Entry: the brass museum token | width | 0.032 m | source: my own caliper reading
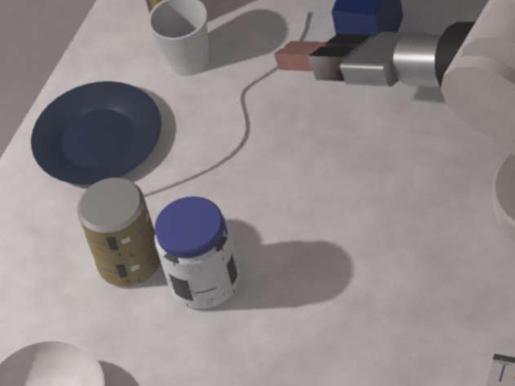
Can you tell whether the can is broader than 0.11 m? No
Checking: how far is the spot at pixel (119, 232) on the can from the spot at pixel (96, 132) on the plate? They're about 0.25 m apart.
